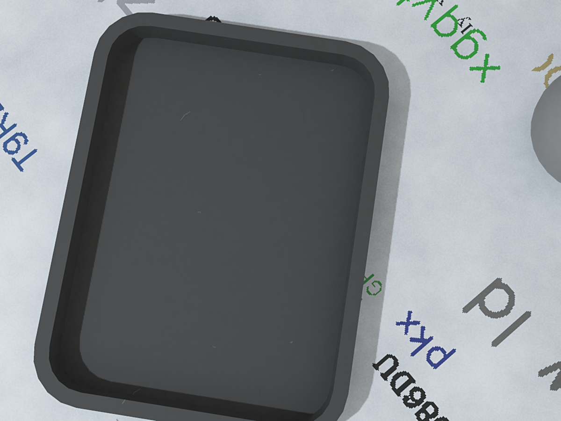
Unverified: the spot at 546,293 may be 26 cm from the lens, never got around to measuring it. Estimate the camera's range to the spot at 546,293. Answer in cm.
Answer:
~33 cm
